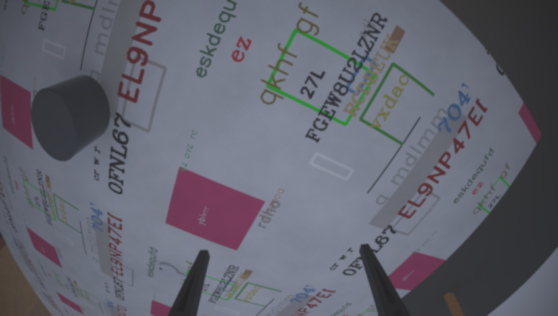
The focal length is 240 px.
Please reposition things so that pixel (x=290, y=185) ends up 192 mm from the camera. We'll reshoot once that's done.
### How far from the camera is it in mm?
~168 mm

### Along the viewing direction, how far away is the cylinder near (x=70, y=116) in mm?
~101 mm

